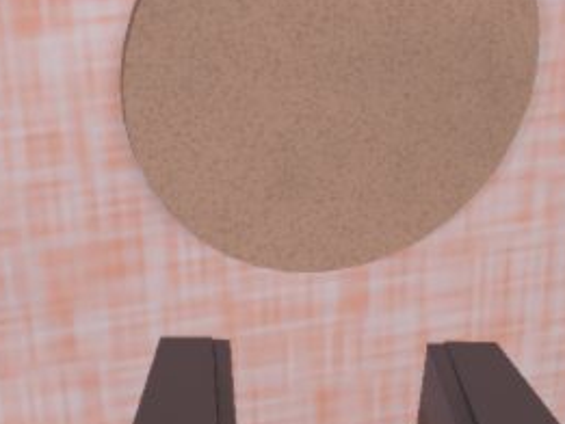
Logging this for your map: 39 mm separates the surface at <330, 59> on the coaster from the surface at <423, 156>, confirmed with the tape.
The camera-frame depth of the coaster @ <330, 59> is 300 mm.
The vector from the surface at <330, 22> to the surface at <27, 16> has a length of 74 mm.
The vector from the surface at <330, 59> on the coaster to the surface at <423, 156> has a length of 39 mm.
